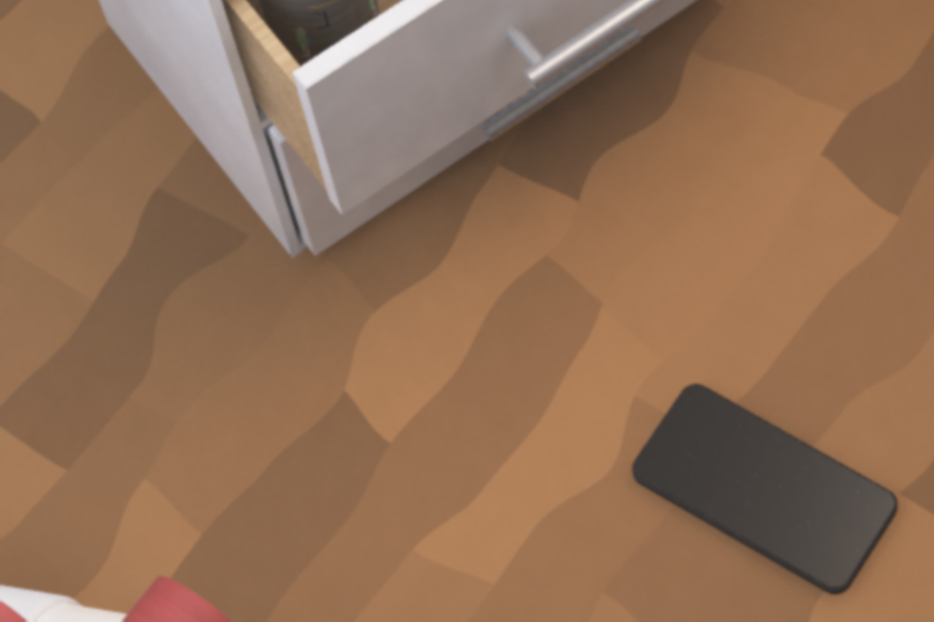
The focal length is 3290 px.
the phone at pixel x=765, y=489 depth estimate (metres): 1.84
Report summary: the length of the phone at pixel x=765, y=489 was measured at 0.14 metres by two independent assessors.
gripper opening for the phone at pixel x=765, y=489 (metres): 0.07
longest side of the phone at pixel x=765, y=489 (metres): 0.14
